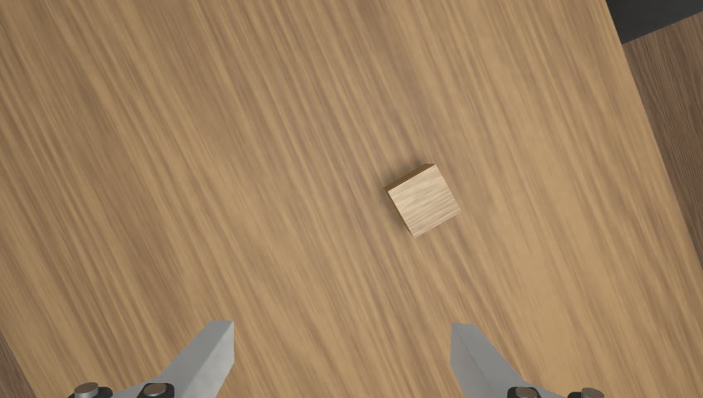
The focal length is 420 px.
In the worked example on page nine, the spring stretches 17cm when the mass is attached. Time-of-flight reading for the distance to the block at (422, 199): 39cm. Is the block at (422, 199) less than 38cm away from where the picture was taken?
no
